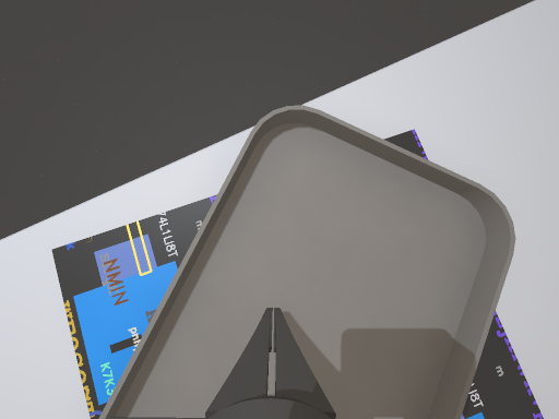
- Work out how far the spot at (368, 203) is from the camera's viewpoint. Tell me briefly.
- Estimated at 207 mm.
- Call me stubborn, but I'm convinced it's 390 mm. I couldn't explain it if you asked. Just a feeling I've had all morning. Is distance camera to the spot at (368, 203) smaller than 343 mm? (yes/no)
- yes
